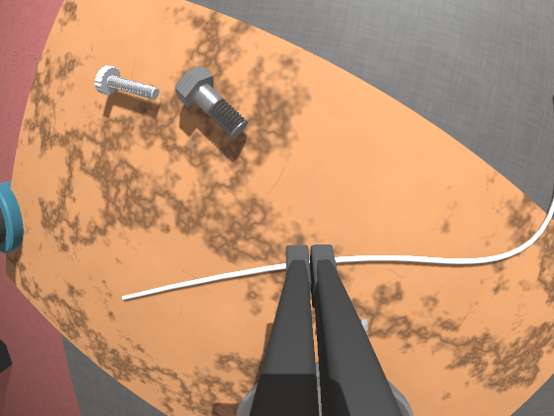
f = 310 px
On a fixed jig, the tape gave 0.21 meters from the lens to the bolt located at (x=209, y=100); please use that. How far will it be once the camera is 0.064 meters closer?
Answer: 0.146 meters
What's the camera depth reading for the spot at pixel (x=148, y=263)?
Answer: Around 0.28 meters
